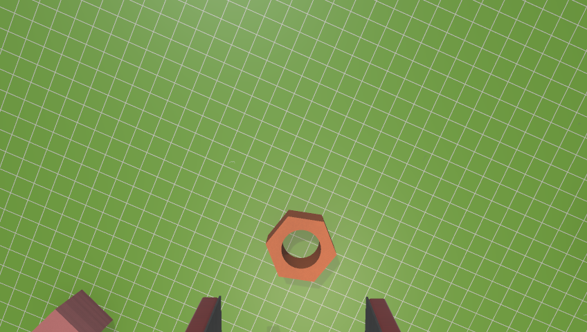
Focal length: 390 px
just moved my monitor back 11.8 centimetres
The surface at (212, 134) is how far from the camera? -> 25.5 centimetres
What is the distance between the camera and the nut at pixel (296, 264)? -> 24.8 centimetres
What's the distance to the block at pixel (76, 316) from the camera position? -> 24.4 centimetres
